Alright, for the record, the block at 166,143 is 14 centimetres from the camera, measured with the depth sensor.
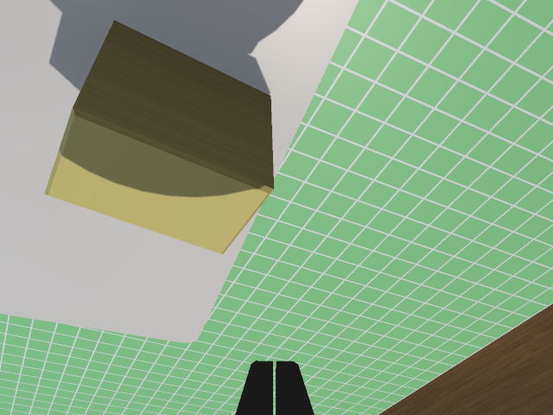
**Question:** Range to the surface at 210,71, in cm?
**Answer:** About 17.9 centimetres.

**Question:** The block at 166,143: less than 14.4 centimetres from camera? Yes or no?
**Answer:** Yes.

